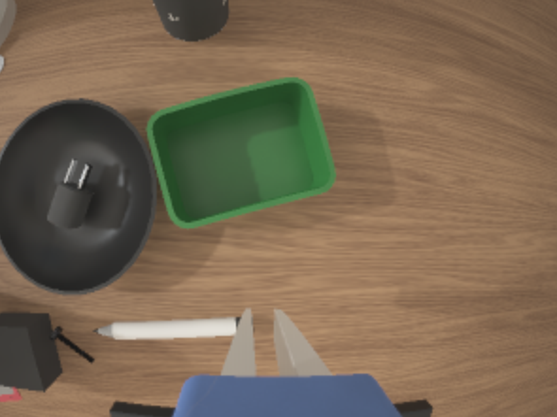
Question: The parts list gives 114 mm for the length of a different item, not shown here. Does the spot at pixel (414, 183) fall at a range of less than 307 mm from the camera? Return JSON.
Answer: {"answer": true}

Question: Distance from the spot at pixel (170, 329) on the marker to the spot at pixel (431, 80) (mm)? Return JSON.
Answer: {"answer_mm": 299}

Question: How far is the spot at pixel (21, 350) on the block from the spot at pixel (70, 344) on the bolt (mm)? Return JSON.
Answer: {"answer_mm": 44}

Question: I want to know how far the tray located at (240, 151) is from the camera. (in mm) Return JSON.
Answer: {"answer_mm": 237}

